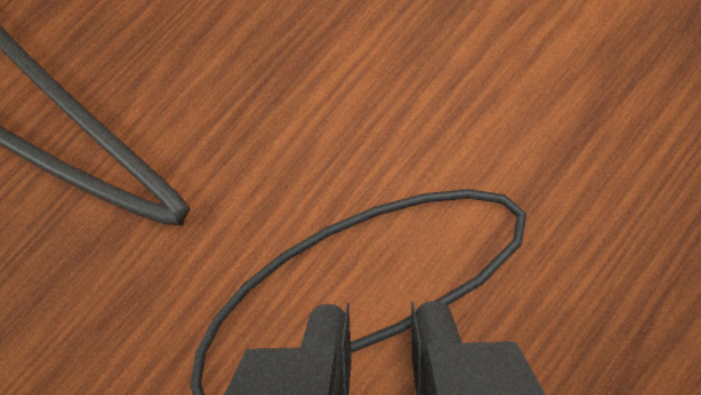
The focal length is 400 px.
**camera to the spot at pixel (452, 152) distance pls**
Approximately 14.8 cm.

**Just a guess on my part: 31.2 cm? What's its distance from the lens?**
Maybe 14.8 cm.

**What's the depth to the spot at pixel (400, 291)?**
Roughly 14.1 cm from the viewpoint.

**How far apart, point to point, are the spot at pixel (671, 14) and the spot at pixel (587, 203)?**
Somewhere around 8.6 cm.

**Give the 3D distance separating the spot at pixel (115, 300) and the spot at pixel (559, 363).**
Straight line: 16.1 cm.

